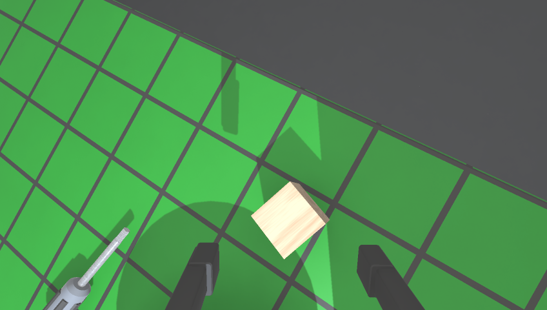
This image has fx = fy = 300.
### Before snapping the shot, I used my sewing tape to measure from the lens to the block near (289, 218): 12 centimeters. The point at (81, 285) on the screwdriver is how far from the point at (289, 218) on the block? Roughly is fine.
approx. 12 centimeters

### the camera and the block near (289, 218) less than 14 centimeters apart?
yes

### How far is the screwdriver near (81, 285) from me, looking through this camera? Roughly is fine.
approx. 16 centimeters

